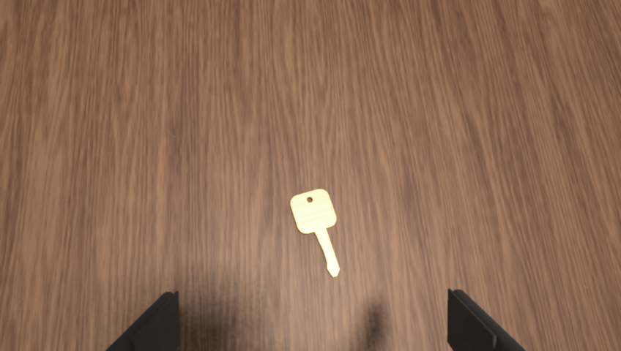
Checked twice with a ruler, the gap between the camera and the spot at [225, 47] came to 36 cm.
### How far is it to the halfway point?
18 cm

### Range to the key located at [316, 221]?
32 cm

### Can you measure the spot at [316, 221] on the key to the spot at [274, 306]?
6 cm

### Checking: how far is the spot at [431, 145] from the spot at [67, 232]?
28 cm

